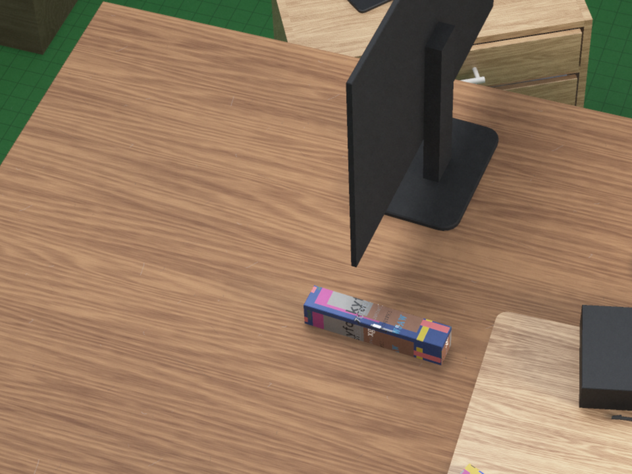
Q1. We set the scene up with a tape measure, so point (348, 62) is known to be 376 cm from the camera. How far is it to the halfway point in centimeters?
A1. Going by the figure you gave, it's 188 cm.

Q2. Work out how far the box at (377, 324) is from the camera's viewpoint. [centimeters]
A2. 326 cm from the camera.

